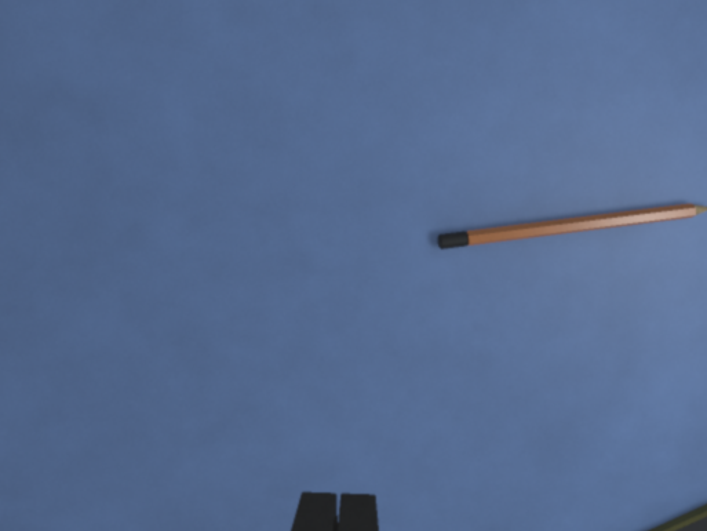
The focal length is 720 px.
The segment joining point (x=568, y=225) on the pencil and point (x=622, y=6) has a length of 10.8 centimetres.
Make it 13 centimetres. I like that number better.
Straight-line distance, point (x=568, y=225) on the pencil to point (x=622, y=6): 10.8 centimetres.
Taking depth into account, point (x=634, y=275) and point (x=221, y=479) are 24 centimetres apart.
